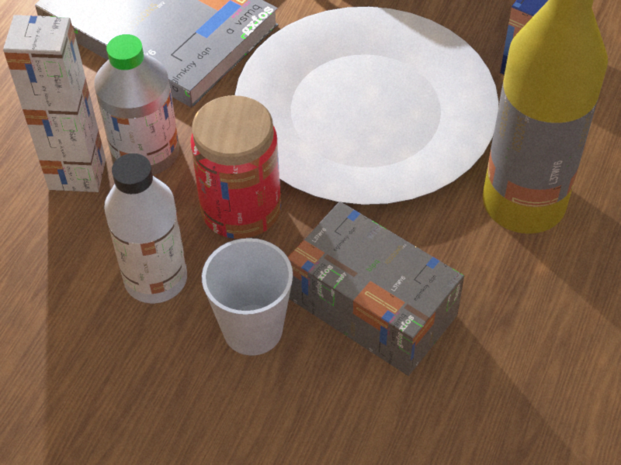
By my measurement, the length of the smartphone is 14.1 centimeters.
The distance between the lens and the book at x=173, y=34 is 113.6 centimeters.
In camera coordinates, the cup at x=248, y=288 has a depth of 95.9 centimeters.
